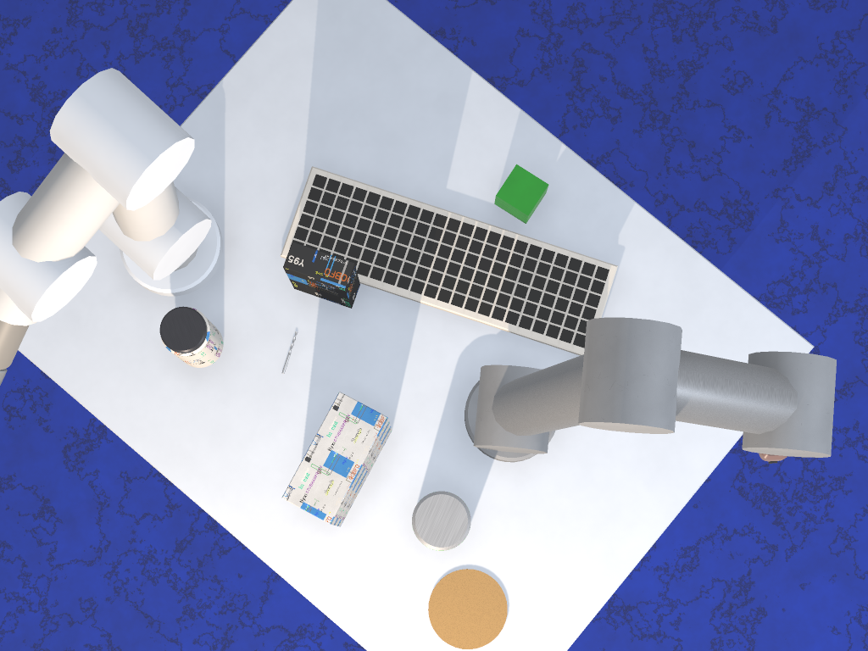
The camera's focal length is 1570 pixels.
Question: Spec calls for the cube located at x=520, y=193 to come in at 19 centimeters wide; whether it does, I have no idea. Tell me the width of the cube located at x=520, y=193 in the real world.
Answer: about 5 centimeters

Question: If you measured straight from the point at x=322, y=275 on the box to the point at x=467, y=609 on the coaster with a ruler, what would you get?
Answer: about 48 centimeters

